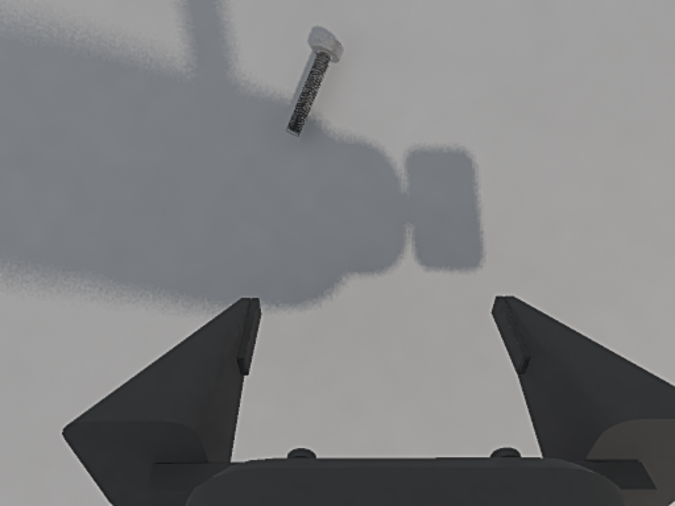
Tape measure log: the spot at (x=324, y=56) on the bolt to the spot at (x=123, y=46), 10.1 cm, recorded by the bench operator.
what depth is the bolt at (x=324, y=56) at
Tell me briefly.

The camera is 19.1 cm from the bolt at (x=324, y=56).

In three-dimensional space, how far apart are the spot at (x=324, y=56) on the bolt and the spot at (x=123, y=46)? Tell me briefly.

You said it's 10.1 cm.

